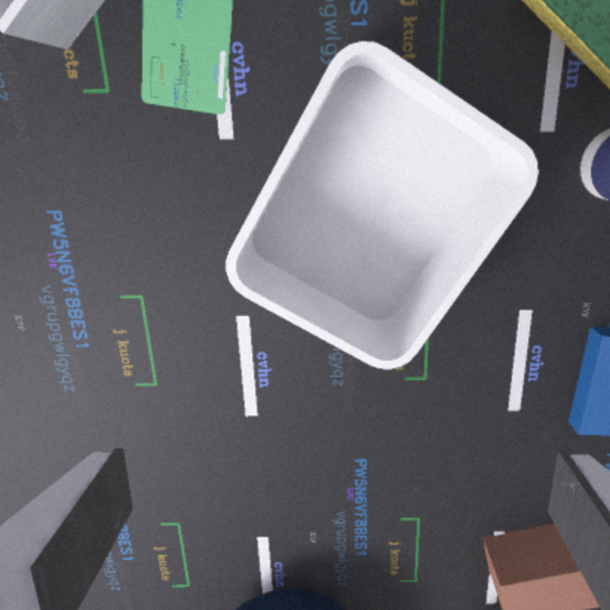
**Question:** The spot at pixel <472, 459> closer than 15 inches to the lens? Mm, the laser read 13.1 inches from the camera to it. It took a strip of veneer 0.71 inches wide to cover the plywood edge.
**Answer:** yes

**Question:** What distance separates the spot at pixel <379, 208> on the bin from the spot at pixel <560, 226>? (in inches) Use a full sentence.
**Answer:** The spot at pixel <379, 208> on the bin and the spot at pixel <560, 226> are 3.9 inches apart.

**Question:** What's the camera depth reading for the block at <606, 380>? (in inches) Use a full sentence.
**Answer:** The distance from the camera to the block at <606, 380> is 11.6 inches.

